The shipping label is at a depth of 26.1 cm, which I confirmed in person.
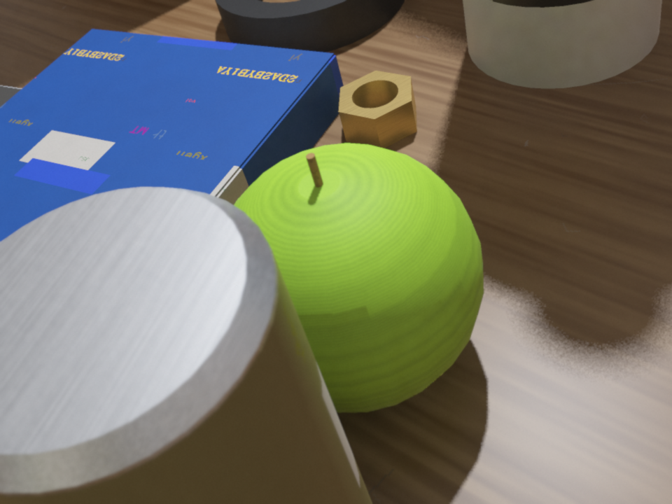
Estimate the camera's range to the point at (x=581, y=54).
Roughly 33 cm.
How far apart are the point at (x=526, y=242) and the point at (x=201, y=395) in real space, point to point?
That's roughly 19.3 cm.
